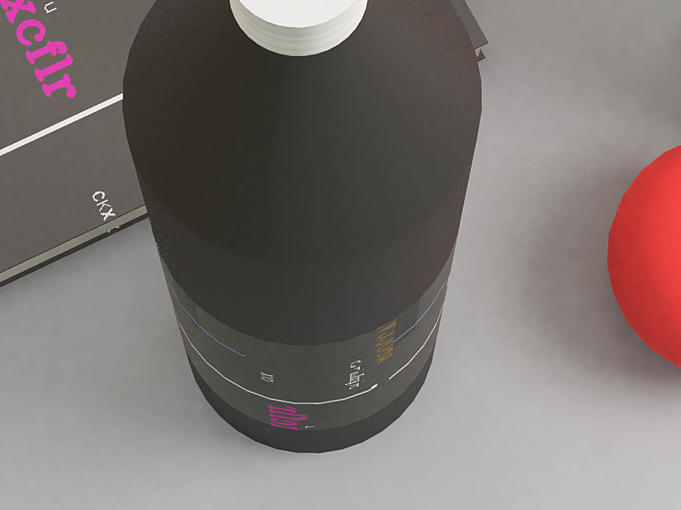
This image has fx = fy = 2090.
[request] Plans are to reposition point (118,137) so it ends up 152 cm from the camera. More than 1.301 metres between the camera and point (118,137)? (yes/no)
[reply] No.
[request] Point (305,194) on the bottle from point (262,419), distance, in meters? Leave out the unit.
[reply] 0.21
